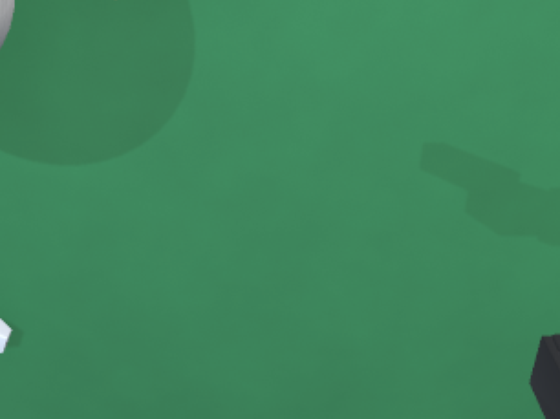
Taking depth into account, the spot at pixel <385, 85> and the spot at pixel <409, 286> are 9.6 cm apart.
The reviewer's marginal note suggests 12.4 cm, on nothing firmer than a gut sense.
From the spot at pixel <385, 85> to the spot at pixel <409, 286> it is 9.6 cm.
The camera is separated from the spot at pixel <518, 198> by 26.8 cm.
